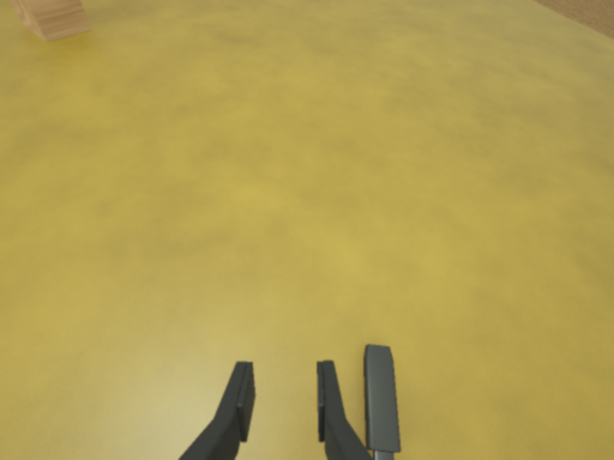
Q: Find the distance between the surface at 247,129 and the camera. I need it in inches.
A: about 9.8in
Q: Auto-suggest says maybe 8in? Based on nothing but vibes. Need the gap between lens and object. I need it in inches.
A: about 9.8in
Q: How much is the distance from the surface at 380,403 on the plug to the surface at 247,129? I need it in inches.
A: about 8.1in
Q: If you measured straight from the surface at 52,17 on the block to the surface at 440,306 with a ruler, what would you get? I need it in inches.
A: about 16.3in
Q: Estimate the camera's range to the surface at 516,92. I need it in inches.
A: about 12.8in
